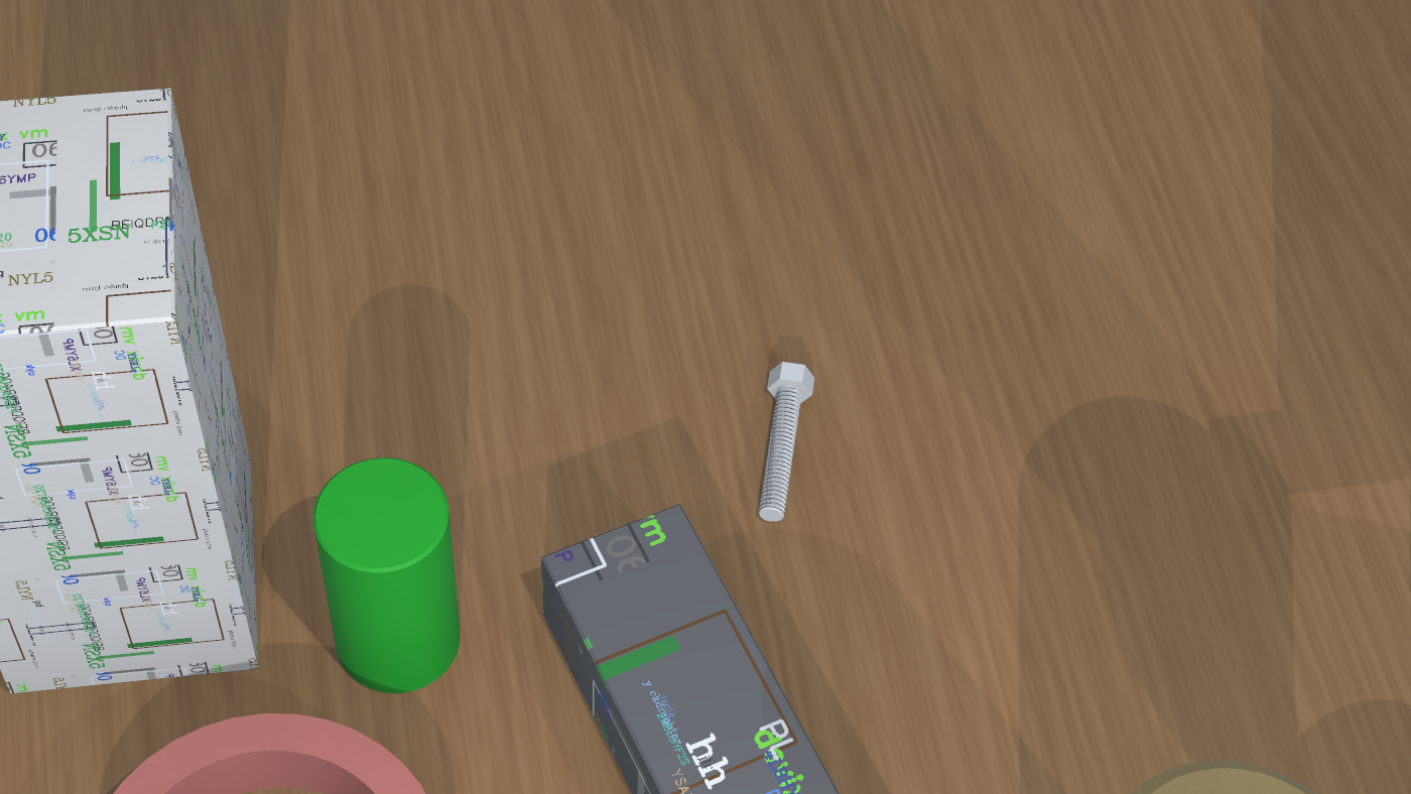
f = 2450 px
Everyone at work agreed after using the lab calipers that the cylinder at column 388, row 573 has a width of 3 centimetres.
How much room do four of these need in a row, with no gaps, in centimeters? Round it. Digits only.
12
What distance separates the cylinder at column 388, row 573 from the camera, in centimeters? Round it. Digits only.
55
